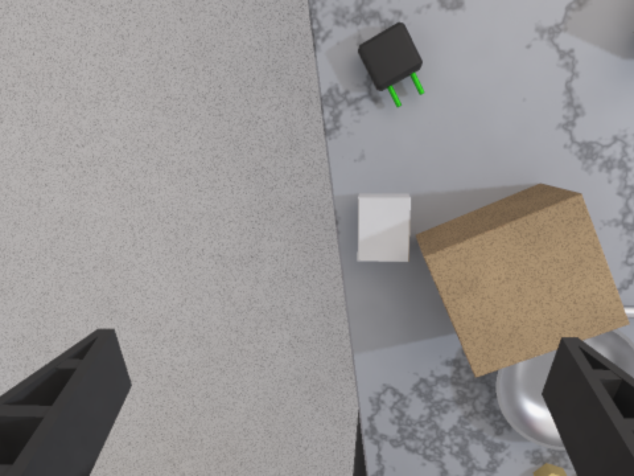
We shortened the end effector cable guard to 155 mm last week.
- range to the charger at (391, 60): 337 mm
